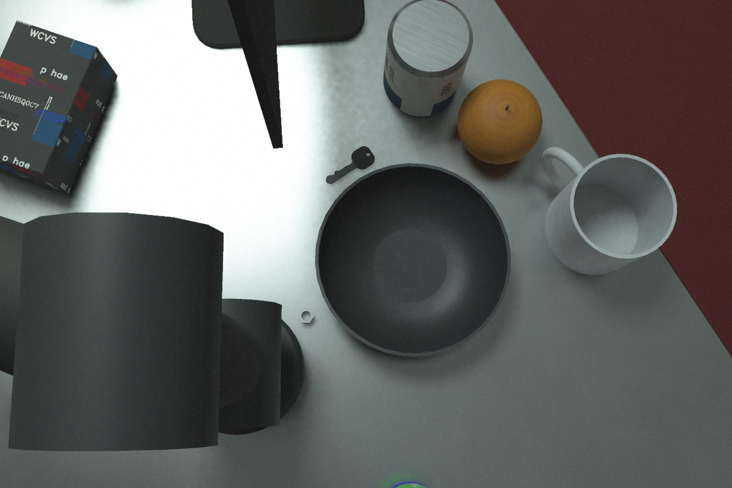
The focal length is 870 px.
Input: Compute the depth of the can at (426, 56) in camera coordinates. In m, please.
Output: roughly 0.74 metres
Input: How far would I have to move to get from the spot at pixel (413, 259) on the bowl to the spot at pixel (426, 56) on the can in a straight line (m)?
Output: roughly 0.191 metres
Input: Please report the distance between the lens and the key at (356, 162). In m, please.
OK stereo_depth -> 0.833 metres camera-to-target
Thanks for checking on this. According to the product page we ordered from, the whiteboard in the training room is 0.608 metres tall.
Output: 0.833 metres
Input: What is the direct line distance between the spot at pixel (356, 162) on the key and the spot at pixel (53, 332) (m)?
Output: roughly 0.51 metres
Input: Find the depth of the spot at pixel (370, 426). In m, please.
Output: roughly 0.792 metres
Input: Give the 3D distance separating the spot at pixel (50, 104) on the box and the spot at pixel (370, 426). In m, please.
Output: roughly 0.407 metres
